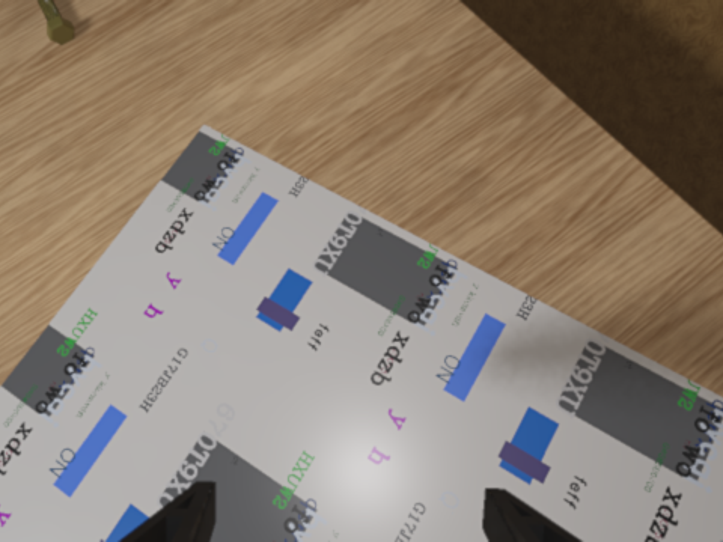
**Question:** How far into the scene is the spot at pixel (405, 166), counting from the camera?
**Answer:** It's about 26.3 cm away.

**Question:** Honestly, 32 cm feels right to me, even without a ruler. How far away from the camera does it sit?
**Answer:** Depth: 26.3 cm.

